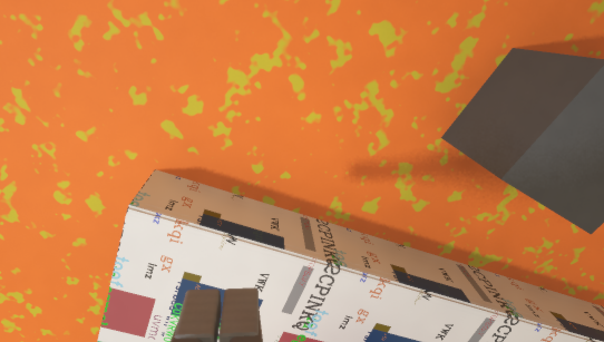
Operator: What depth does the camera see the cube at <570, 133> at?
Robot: About 11.6 cm
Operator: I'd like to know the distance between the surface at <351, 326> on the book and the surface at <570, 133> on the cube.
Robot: About 10.6 cm
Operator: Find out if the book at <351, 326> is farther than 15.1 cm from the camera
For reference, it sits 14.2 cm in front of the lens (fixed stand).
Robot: No
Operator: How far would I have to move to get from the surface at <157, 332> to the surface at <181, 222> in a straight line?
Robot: About 5.1 cm
